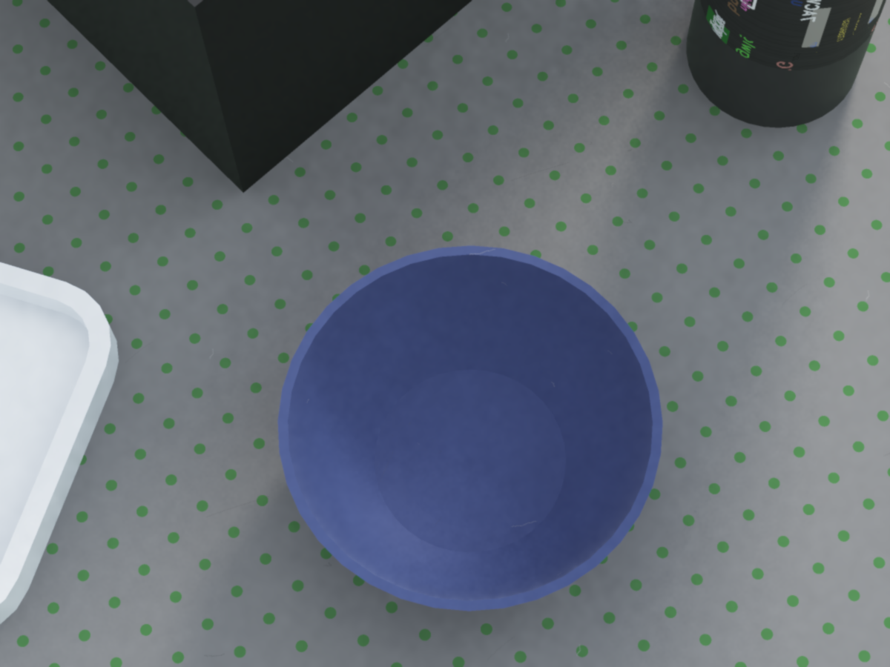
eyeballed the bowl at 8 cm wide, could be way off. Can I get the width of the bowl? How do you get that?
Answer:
Depth ≈ 56.3 cm
Opposite edges: (279, 412), (660, 444)
Apparent size = √((660 − 279)² + (444 − 412)²) = 382 px
Focal length ≈ 1890 px
True size = depth × apparent size / focal length = 56.3 × 382 / 1890 = 11.4 cm
